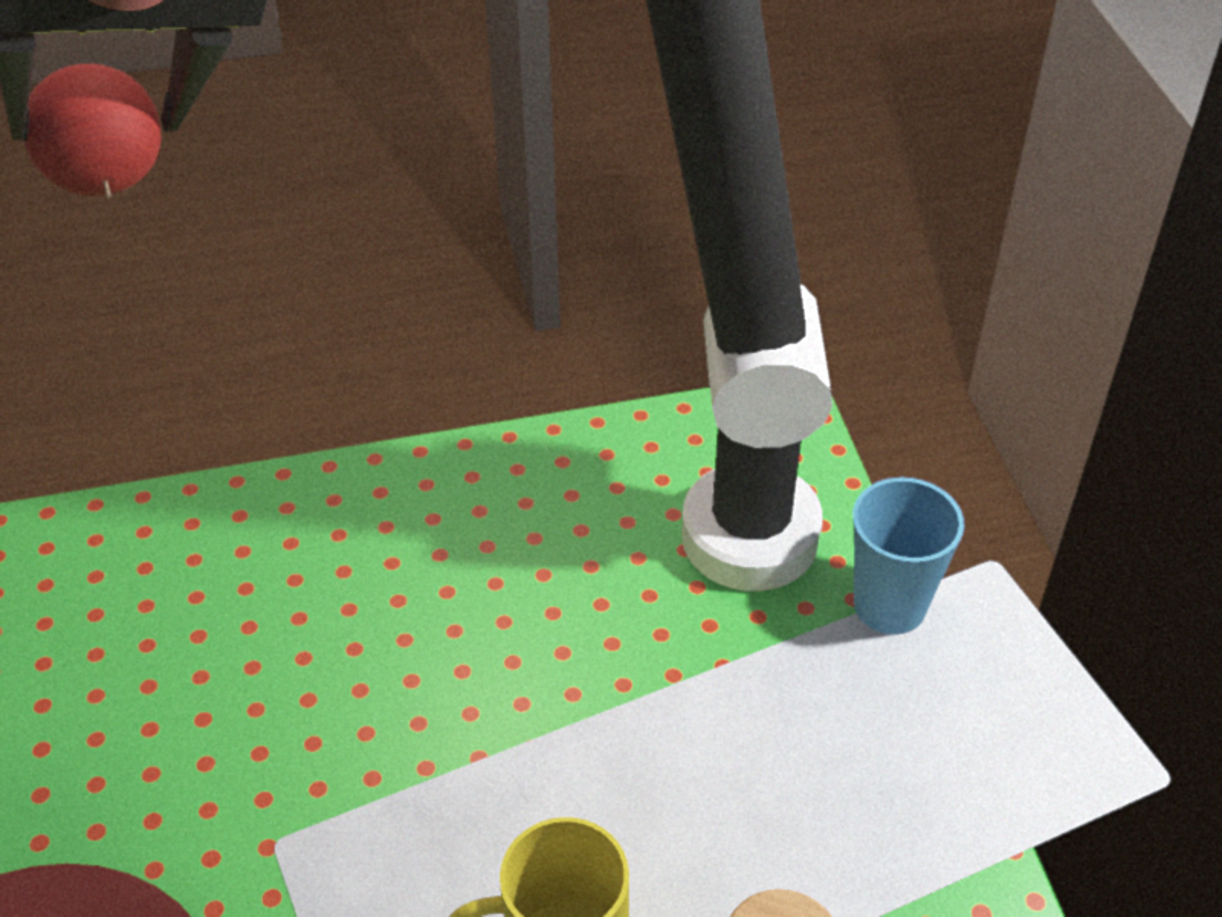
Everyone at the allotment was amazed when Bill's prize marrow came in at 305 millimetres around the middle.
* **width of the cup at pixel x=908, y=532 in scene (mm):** 64
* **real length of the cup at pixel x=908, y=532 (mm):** 109
